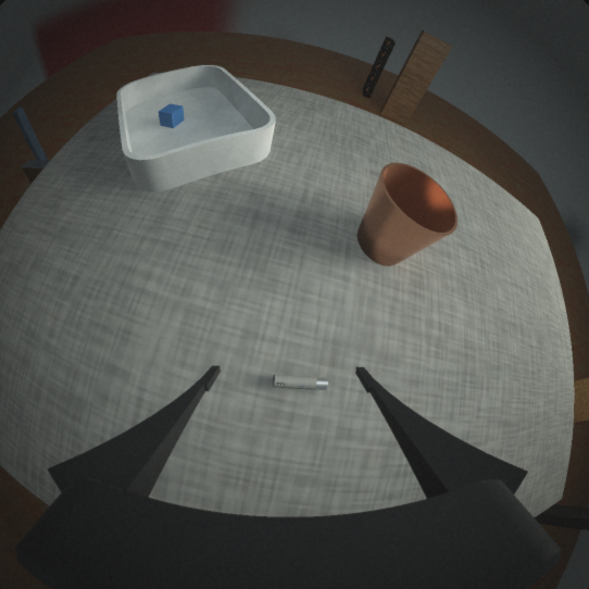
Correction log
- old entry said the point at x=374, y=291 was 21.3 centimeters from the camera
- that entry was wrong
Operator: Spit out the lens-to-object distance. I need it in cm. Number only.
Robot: 25.2
